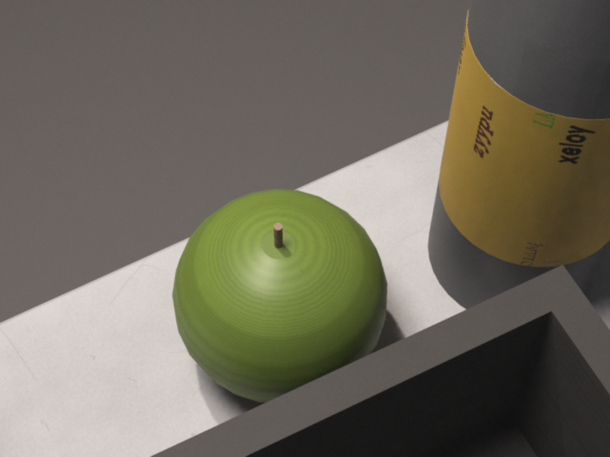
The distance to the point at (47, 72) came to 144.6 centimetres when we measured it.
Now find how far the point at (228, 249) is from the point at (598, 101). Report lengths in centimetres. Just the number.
11.4
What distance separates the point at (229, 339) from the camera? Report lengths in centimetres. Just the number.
33.6
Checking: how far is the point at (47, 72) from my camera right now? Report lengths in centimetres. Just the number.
144.6
